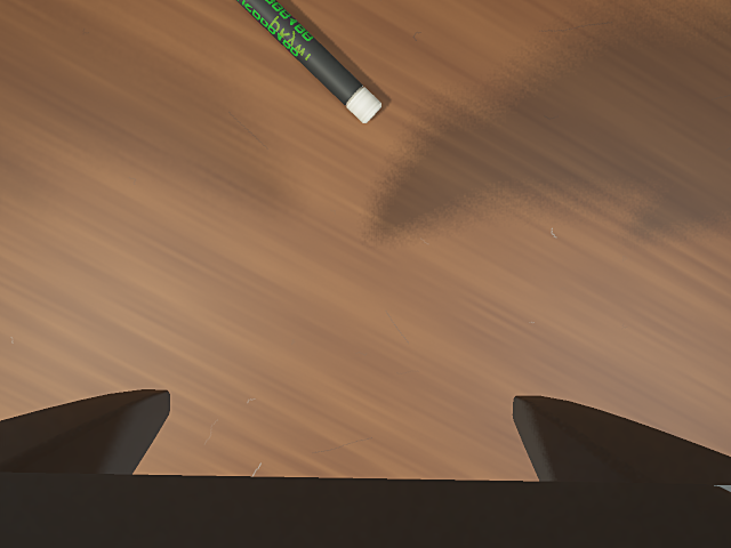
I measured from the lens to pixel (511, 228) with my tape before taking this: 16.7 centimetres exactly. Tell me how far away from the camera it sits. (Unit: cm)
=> 16.7 centimeters
